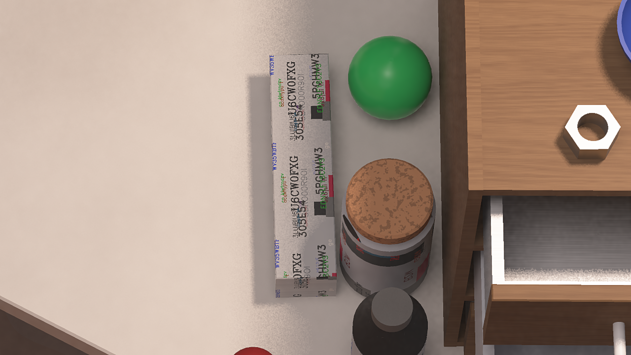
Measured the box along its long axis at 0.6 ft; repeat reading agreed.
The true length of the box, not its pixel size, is 0.6 ft.
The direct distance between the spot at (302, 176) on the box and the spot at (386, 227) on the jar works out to 0.4 ft.
